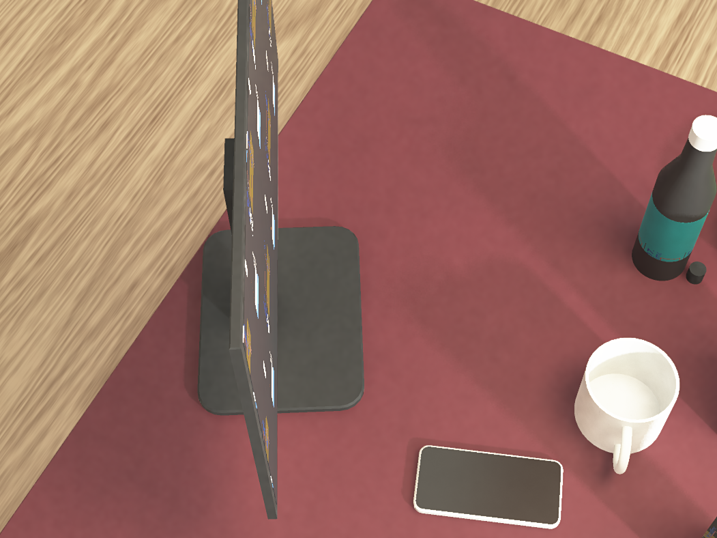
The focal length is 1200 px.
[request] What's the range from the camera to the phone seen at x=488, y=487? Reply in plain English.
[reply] Roughly 1170 mm.
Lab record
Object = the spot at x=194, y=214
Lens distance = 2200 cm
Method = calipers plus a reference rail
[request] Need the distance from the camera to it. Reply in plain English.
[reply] 2200 cm can't be right. It looks like about 2221 mm.
